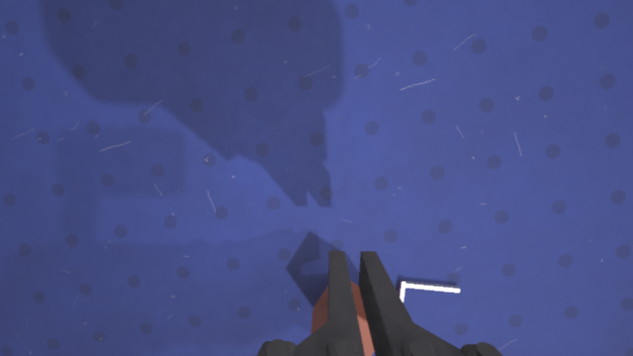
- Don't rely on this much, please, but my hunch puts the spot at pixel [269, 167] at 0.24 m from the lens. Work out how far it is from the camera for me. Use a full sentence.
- The spot at pixel [269, 167] has a depth from the camera of 0.132 m.
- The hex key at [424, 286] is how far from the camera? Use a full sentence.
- Relative to the camera, the hex key at [424, 286] sits at a depth of 0.132 m.
